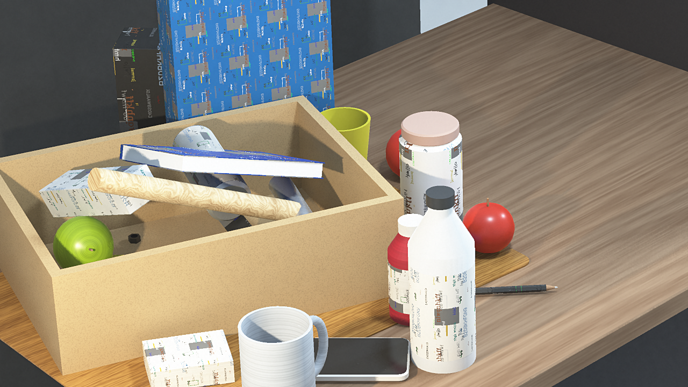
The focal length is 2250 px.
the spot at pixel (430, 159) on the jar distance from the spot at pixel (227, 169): 0.25 m
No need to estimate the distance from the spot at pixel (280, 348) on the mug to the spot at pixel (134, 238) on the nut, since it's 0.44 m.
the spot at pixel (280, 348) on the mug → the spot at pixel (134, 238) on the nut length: 0.44 m
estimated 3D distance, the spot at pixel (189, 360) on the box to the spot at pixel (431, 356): 0.24 m
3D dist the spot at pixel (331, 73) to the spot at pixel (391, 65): 0.35 m
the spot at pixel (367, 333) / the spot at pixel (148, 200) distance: 0.27 m
